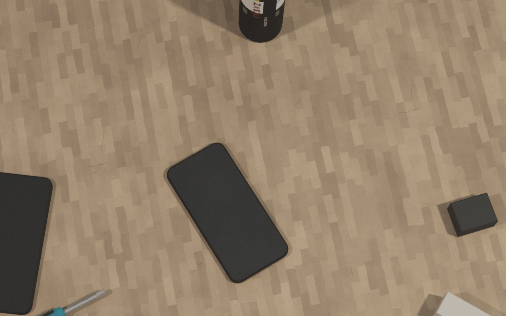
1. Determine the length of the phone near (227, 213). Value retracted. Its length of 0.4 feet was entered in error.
about 0.5 feet
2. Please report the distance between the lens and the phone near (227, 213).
about 4.6 feet
